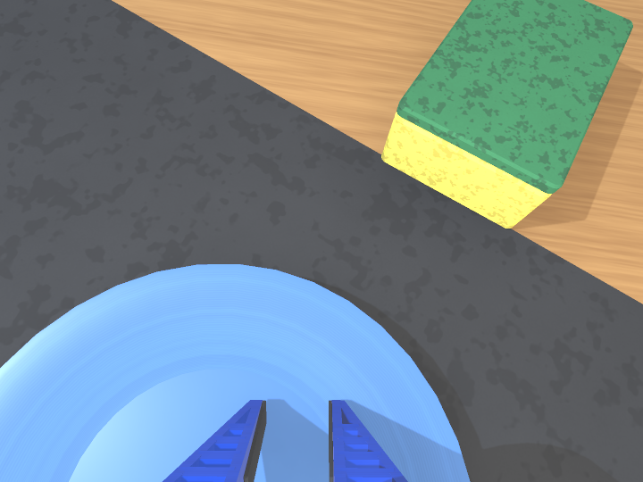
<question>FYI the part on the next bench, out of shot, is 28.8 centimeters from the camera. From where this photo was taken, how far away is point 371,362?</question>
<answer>14.3 centimeters</answer>
